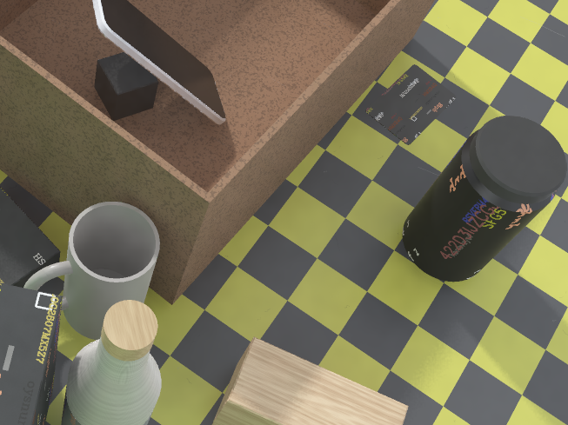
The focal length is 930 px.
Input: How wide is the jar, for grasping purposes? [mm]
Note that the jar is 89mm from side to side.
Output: 89
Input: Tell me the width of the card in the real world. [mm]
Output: 60
